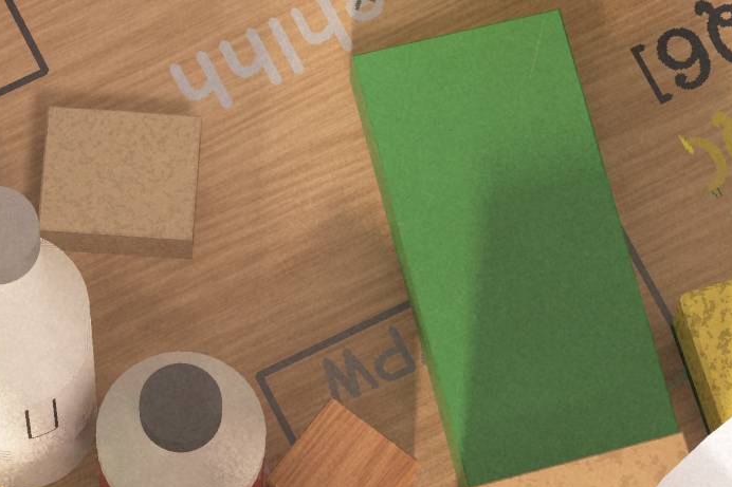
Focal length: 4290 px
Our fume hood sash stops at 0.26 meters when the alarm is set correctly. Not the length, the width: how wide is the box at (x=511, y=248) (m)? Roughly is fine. 0.1 meters
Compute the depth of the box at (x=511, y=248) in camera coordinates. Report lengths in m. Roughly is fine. 1.7 meters
